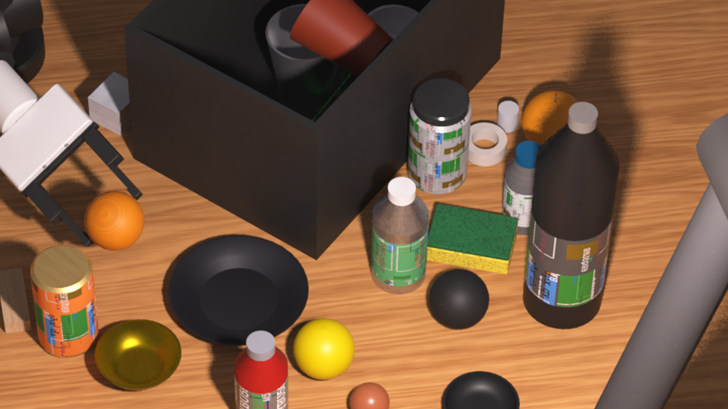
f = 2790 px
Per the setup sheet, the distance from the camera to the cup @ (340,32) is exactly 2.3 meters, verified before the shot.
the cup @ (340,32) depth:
2.3 meters
